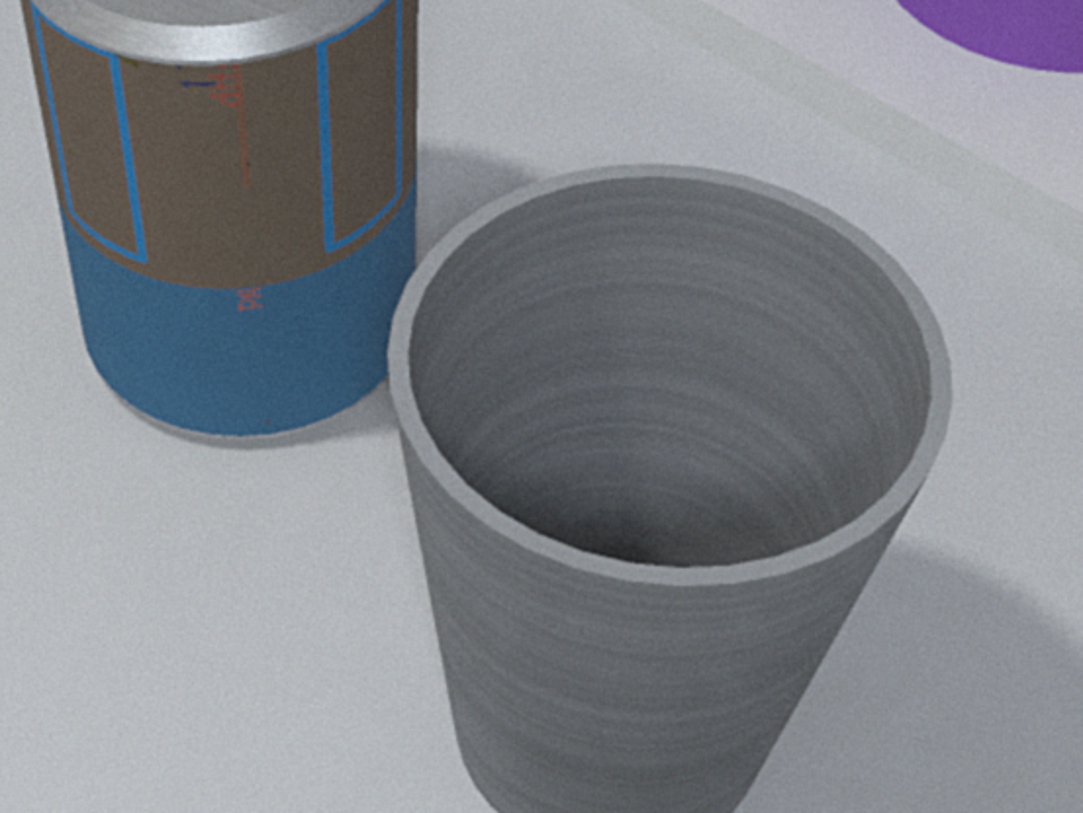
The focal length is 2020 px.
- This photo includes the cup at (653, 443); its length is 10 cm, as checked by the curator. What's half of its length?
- 5 cm
